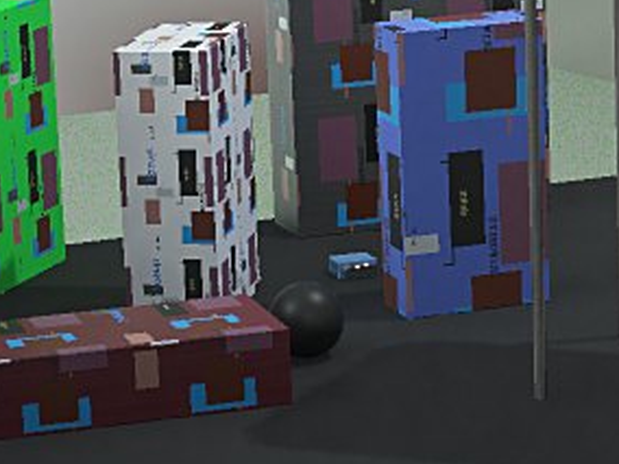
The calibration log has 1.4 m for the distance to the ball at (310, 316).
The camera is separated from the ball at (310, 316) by 1.4 m.
